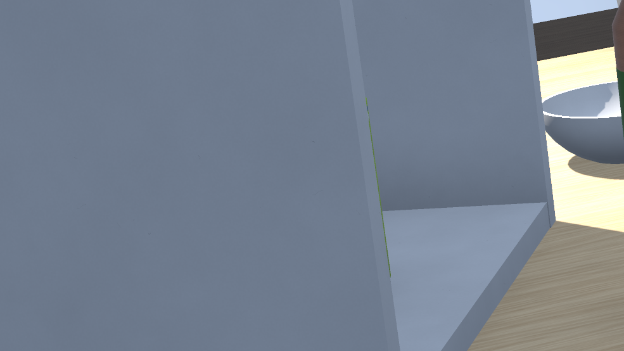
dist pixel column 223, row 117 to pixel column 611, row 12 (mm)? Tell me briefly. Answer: 5029 mm or so.
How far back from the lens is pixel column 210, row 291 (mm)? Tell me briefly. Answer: Approximately 663 mm.
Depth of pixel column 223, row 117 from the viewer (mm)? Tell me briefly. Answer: Close to 644 mm.
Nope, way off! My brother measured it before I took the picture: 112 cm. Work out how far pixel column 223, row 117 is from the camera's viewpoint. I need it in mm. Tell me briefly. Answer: The depth is 1120 mm.
